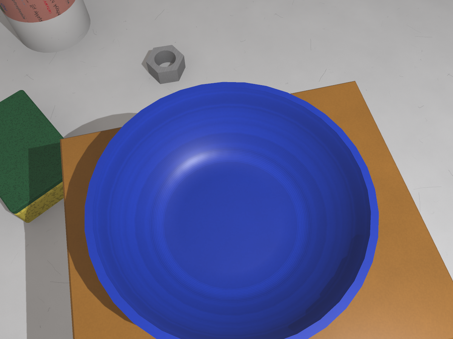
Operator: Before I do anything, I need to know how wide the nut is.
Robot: 3.6 centimetres
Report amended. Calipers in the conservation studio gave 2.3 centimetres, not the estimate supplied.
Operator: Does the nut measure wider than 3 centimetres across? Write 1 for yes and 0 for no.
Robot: 0
